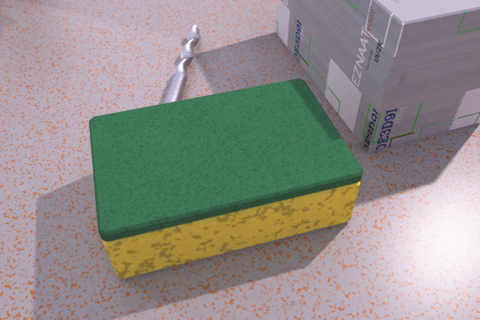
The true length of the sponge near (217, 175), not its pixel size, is 10 centimetres.
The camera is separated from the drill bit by 28 centimetres.
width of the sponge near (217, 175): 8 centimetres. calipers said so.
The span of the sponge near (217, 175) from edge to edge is 8 centimetres.
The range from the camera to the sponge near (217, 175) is 20 centimetres.
